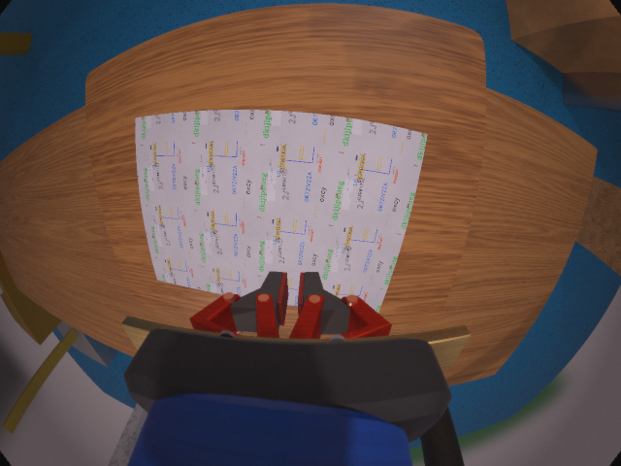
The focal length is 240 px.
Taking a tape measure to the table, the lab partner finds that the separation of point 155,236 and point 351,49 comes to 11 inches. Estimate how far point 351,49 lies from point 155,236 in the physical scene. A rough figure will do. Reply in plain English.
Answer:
It comes to 11 inches.
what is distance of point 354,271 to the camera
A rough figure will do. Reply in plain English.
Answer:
The depth is 9 inches.
